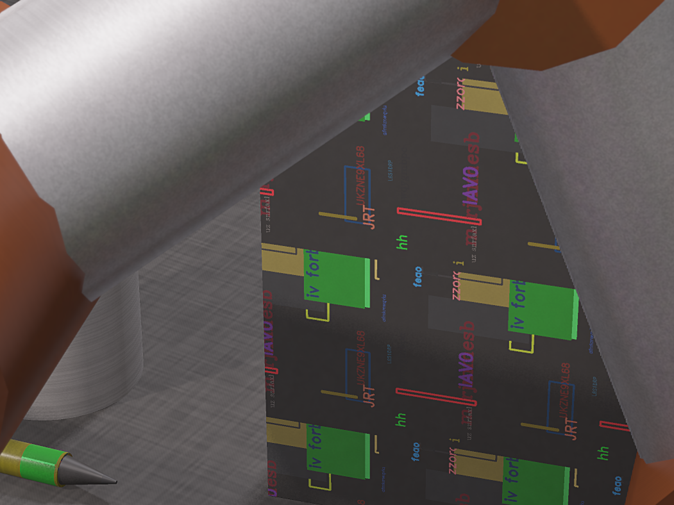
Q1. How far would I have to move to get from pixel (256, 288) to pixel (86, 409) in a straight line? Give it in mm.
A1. Roughly 131 mm

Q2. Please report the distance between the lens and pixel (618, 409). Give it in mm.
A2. Roughly 942 mm

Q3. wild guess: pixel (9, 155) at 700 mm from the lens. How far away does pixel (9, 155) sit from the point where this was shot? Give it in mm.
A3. Roughly 639 mm

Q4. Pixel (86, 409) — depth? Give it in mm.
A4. Roughly 1071 mm

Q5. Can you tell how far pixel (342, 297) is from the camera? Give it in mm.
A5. Roughly 954 mm

